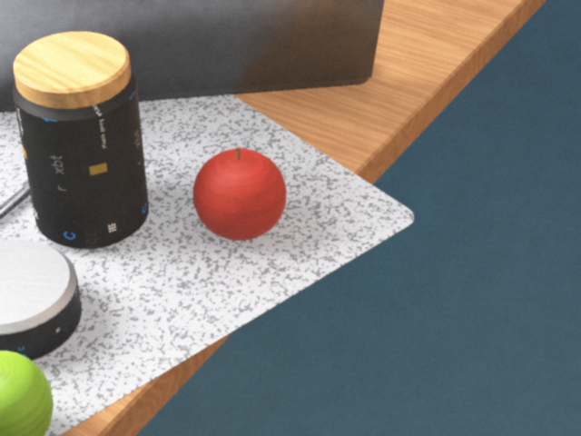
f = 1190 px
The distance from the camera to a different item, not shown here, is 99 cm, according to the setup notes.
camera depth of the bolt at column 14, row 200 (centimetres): 83.1
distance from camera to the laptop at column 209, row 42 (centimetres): 89.2
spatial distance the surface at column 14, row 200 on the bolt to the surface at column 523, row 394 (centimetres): 95.2
